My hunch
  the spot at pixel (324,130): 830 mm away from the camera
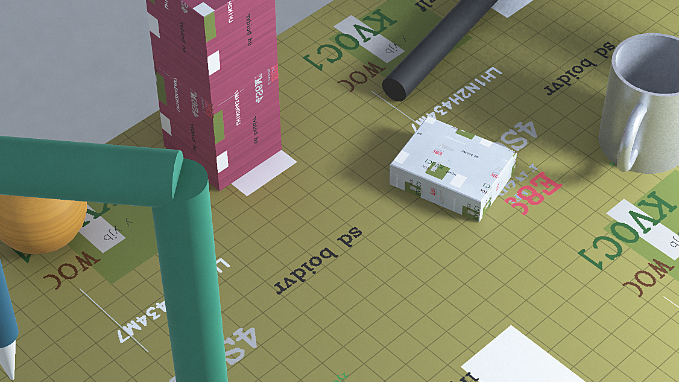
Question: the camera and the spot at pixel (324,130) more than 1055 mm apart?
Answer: Yes.

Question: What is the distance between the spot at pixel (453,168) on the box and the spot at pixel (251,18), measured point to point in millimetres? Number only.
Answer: 211

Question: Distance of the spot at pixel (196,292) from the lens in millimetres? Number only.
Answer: 665

